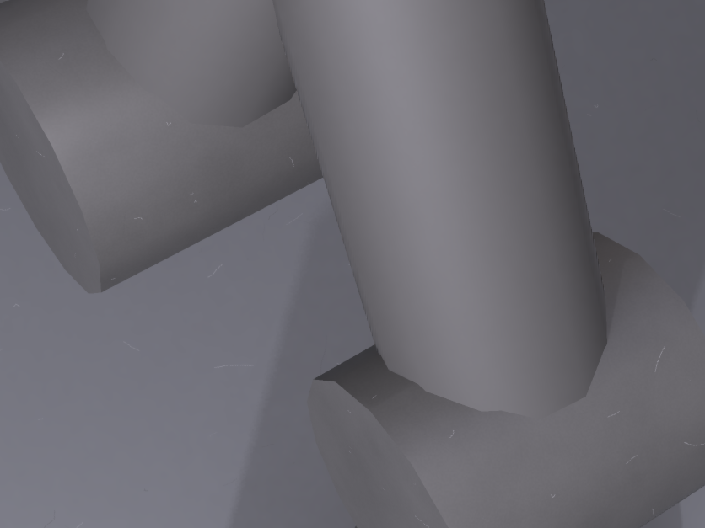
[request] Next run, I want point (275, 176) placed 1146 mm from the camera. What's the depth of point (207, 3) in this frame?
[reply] 486 mm
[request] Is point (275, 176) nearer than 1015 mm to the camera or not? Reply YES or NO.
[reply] YES
